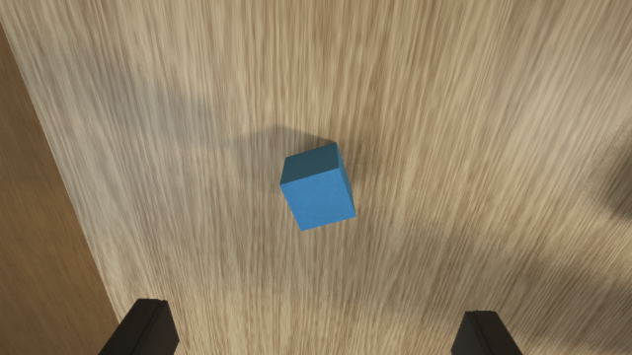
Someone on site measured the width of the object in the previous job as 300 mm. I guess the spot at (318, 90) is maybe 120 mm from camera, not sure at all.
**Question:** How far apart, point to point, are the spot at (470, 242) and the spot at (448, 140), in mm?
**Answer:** Approx. 81 mm.

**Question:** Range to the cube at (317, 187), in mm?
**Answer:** Approx. 161 mm.

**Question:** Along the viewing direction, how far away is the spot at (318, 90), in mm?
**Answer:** Approx. 168 mm.

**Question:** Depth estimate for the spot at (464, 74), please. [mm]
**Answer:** Approx. 163 mm.

